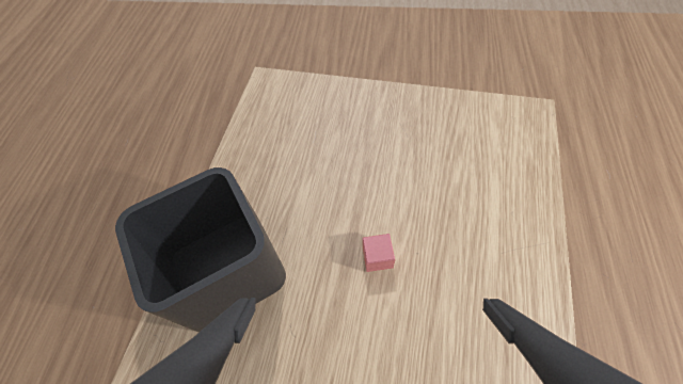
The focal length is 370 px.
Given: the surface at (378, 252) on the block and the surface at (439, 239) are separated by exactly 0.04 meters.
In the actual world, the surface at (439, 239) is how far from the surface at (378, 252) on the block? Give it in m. 0.04 meters.
